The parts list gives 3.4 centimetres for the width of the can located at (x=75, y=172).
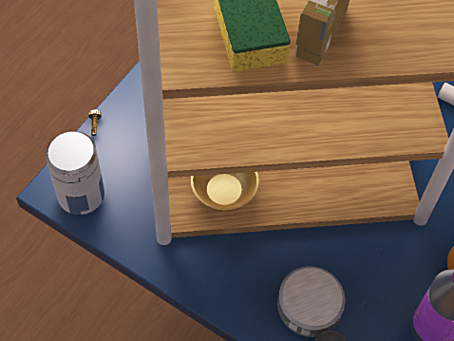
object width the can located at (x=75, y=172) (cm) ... 3.4
